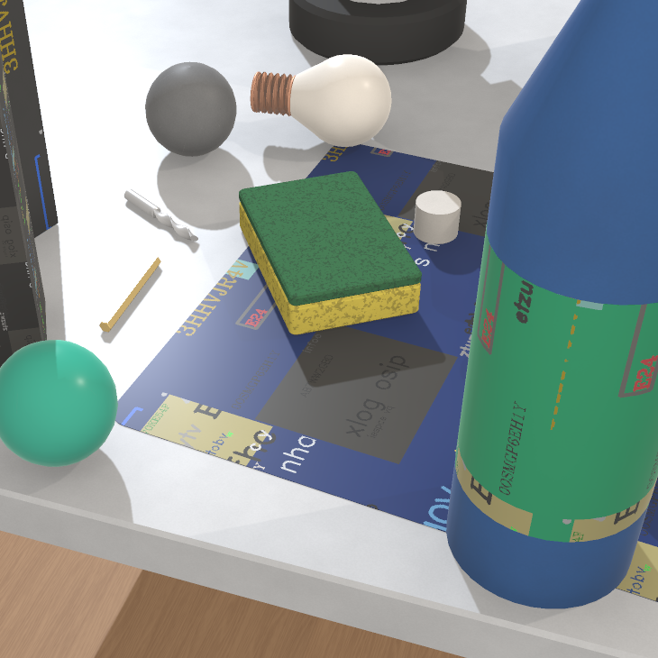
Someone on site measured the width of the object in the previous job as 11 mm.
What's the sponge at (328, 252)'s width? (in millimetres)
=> 76 mm
